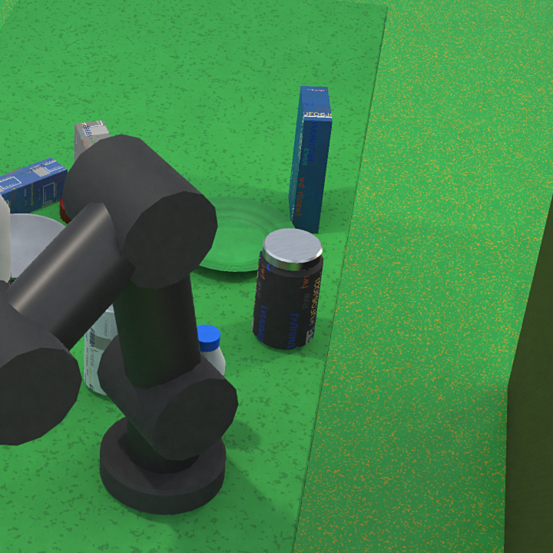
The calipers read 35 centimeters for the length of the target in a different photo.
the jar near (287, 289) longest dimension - 14 centimeters
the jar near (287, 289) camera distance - 171 centimeters
